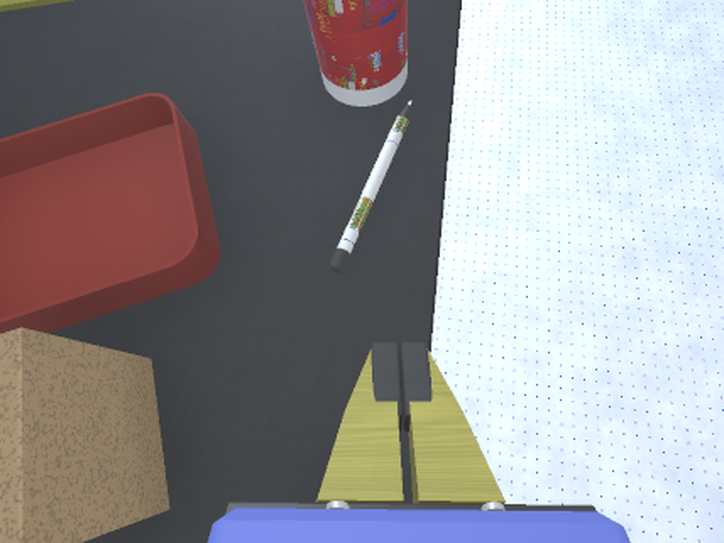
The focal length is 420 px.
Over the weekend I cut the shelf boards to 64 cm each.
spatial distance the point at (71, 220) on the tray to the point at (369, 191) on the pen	19.2 cm
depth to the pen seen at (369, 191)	25.3 cm
